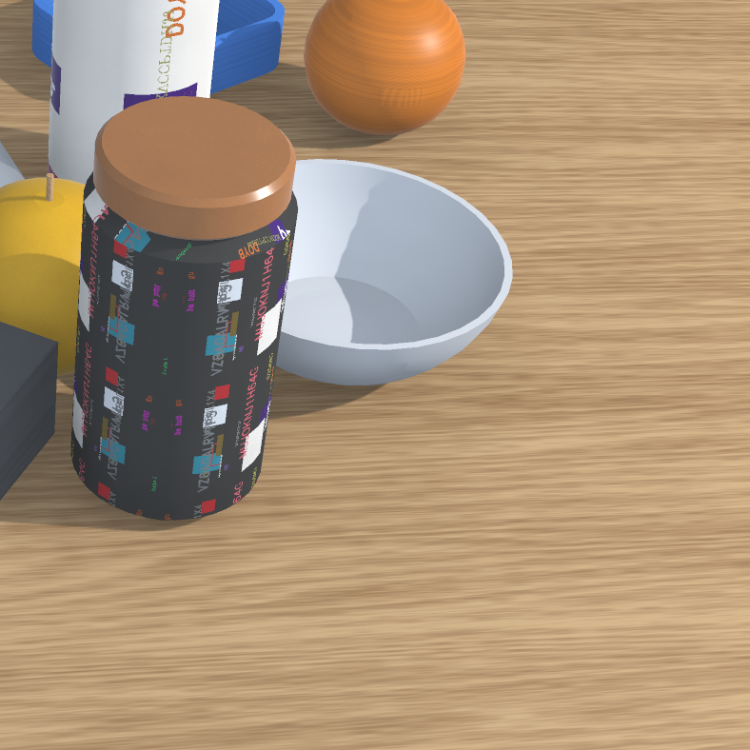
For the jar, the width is 6.4 centimeters.
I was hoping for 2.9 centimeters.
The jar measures 6.4 centimeters across.
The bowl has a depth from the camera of 71 centimeters.
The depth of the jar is 53.7 centimeters.
